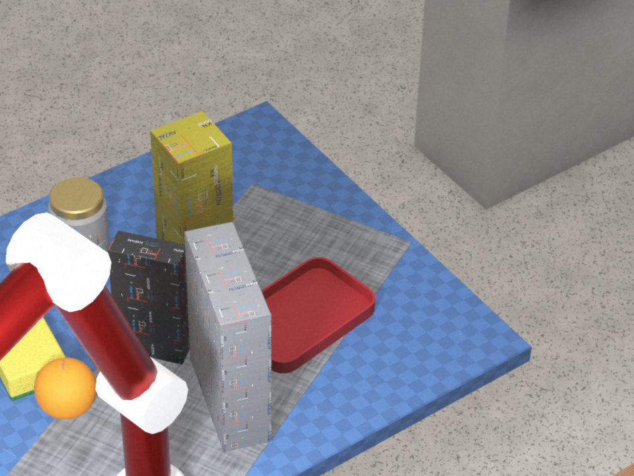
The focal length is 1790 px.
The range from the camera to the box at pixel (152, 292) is 209 centimetres.
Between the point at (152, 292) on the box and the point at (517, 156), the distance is 150 centimetres.
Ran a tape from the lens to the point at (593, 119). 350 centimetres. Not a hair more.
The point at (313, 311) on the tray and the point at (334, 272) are 7 centimetres apart.
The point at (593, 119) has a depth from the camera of 350 centimetres.
